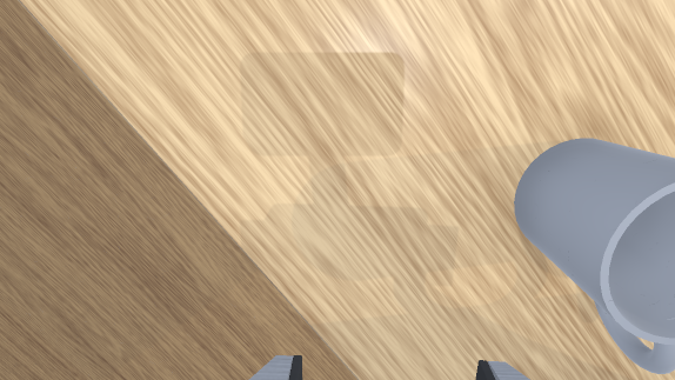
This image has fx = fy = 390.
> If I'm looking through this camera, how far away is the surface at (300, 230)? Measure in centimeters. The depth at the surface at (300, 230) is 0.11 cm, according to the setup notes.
About 22.5 cm, going by the photo. Is 0.11 cm a typo?
